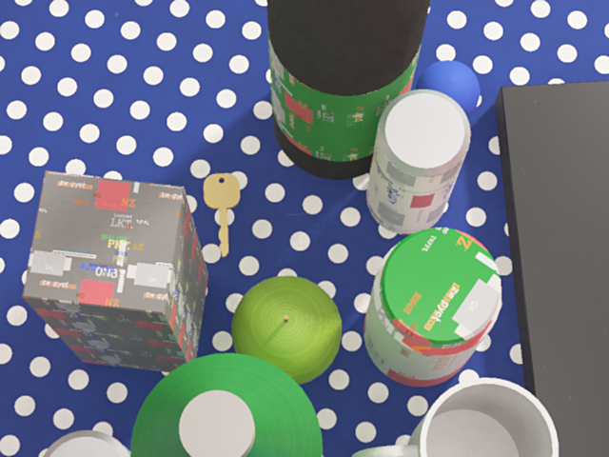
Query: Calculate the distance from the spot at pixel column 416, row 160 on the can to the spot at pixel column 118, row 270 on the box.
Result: 7.3 inches
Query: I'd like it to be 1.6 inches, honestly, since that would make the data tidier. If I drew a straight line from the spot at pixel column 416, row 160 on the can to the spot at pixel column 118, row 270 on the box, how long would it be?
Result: 7.3 inches
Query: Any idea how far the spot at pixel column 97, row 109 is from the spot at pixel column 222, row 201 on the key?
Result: 4.3 inches
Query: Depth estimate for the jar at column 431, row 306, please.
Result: 28.1 inches
